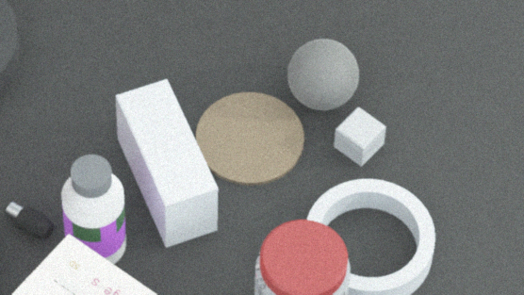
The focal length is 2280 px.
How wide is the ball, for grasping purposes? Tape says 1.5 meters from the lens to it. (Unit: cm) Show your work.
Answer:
Depth: about 150.0 cm, as given
Opposite edges: (287, 74), (358, 74)
Size in pixels = 358 - 287 = 71 px
True size = depth * size in pixels / focal length = 150.0 * 71 / 2280 = 4.7 cm
